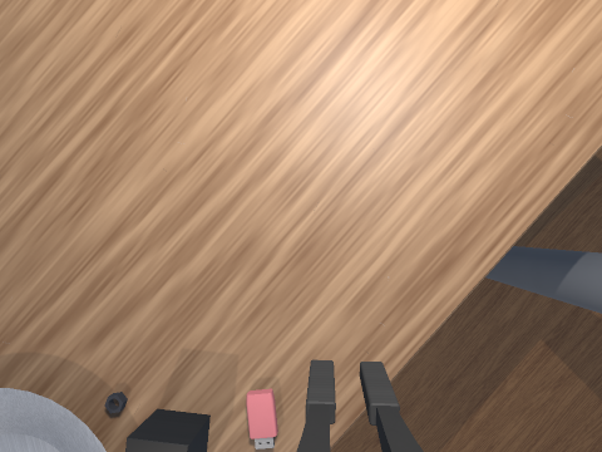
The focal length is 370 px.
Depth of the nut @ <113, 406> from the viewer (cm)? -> 30.1 cm
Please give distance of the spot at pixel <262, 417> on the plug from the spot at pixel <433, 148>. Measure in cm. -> 24 cm
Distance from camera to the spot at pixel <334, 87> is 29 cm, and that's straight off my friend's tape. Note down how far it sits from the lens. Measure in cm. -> 29 cm
